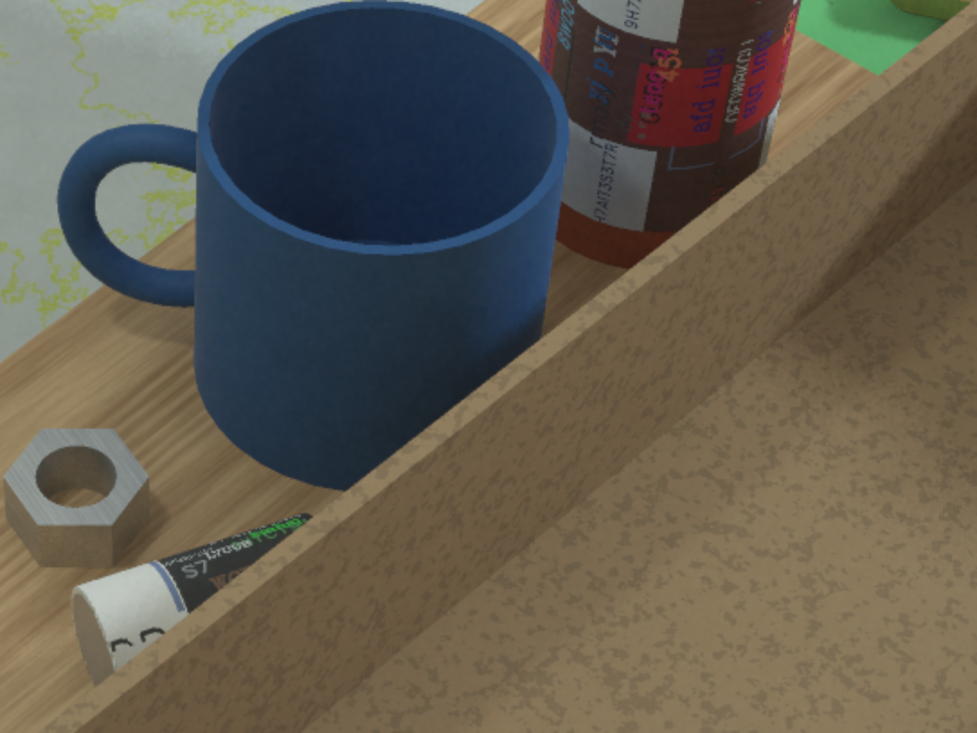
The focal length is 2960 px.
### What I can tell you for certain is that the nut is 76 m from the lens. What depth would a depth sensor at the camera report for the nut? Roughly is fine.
76 m can't be right. It looks like about 76 centimeters.

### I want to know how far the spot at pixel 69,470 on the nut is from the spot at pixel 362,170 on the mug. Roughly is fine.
12 centimeters

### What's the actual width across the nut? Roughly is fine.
4 centimeters

